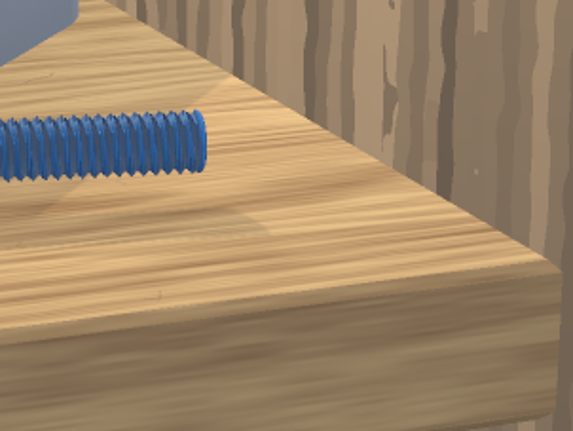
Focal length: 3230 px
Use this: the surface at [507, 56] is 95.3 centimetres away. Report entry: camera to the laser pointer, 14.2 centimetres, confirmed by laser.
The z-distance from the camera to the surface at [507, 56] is 95.3 centimetres.
